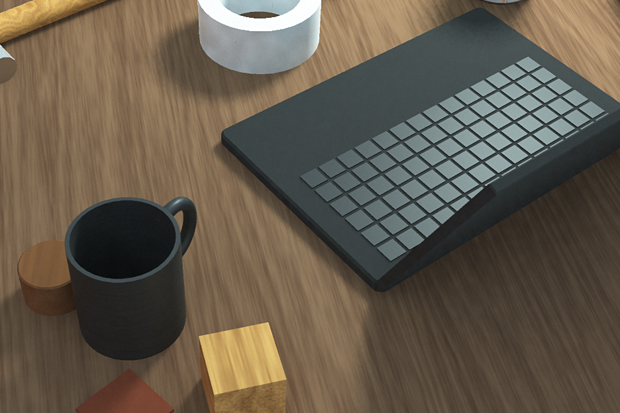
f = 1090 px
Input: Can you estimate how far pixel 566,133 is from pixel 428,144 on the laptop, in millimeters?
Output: ~120 mm.
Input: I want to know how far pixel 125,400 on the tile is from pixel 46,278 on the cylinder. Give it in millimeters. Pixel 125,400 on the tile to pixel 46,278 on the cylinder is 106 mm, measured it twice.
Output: 106 mm.
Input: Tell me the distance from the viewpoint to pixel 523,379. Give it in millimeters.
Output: ~763 mm.
